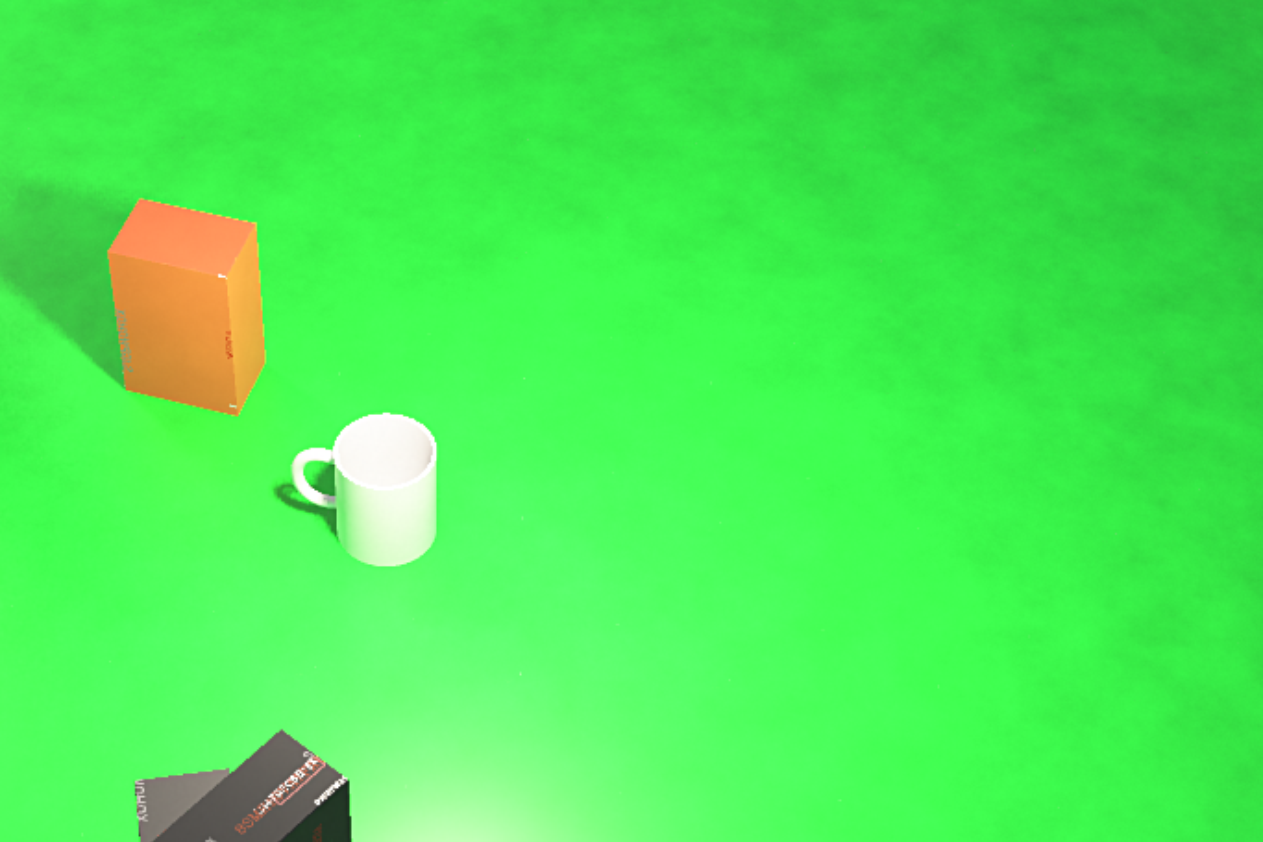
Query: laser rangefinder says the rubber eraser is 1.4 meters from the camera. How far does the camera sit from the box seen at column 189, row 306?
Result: 1.93 meters.
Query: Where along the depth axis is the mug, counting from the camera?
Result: The camera is 1.85 meters from the mug.
